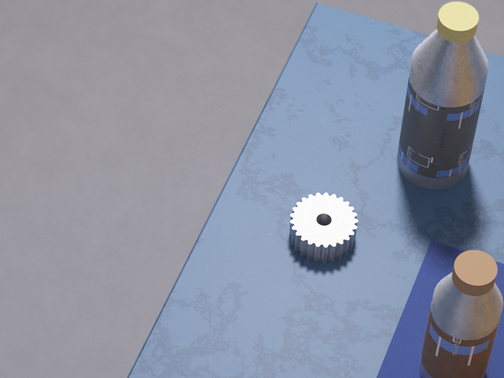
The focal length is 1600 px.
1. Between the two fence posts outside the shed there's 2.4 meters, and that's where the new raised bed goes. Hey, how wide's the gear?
0.05 meters
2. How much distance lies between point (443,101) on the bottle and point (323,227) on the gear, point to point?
0.14 meters
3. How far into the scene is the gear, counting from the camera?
1.27 meters
